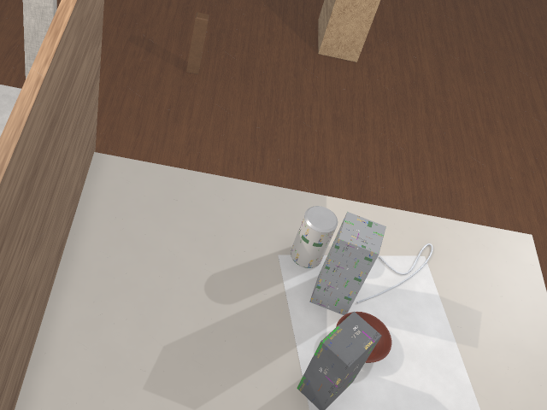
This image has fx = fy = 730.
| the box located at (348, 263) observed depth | 1294 mm |
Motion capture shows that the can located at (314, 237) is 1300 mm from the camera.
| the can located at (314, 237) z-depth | 1300 mm |
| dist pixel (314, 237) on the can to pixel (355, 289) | 120 mm |
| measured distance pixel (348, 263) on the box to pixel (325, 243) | 108 mm |
